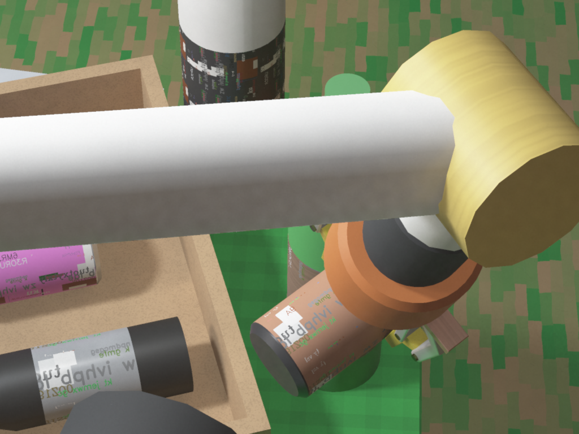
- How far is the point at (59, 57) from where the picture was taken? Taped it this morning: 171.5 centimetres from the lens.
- 171.5 centimetres from the camera.
